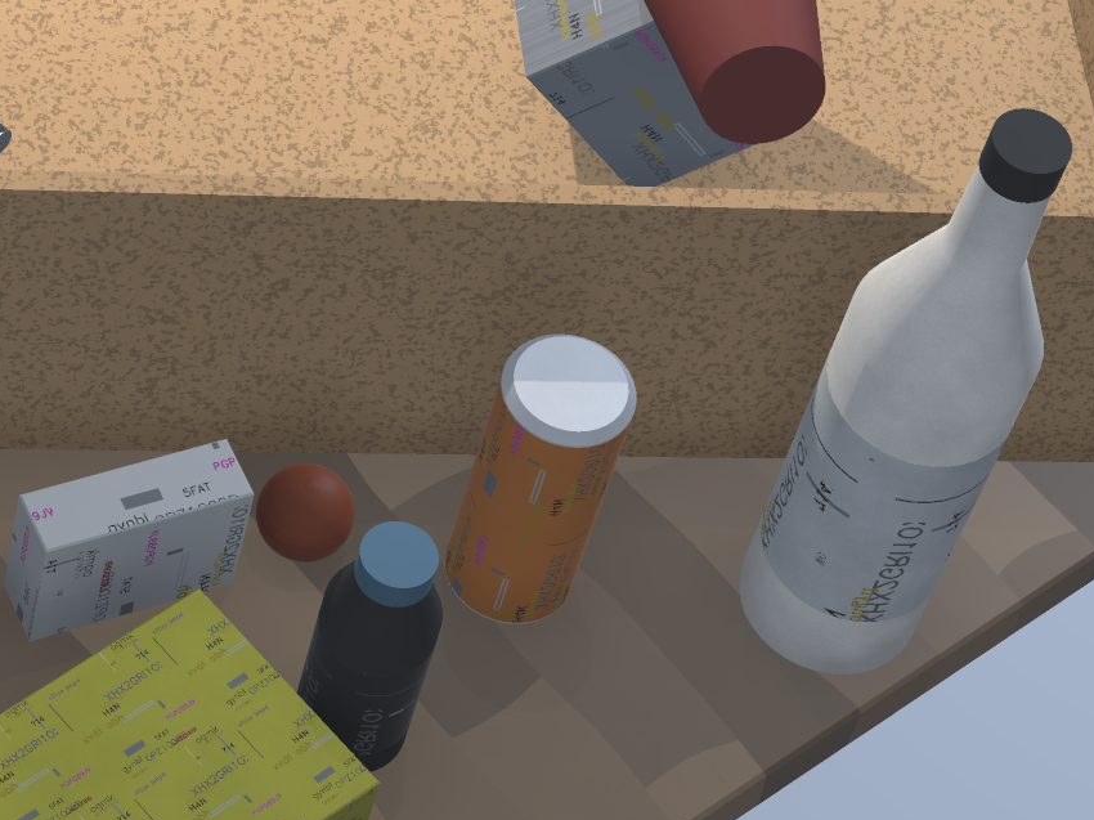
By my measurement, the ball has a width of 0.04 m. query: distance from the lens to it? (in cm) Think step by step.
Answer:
Real size ≈ 4.0 cm (from the question)
Opposite edges: (256, 512), (354, 512)
Apparent size = 354 - 256 = 98 px
Focal length ≈ 4390 px
Distance from the camera = focal length * real size / apparent size = 4390 * 4.0 / 98 = 179.2 cm
